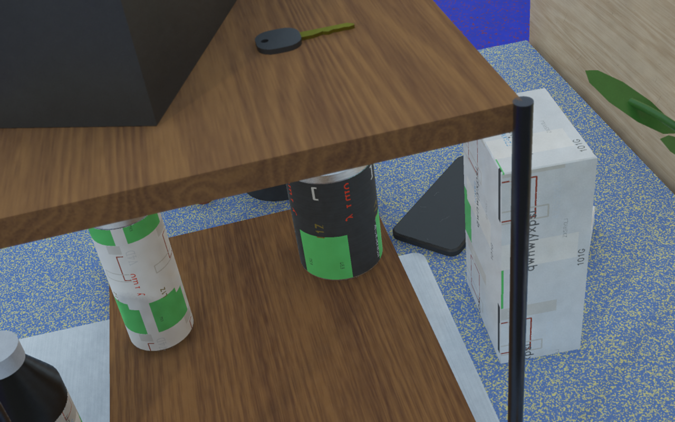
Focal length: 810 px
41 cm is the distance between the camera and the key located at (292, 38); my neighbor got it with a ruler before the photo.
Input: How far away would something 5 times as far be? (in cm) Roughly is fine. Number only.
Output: 205
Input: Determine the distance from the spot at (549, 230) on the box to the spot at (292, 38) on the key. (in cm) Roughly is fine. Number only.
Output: 24
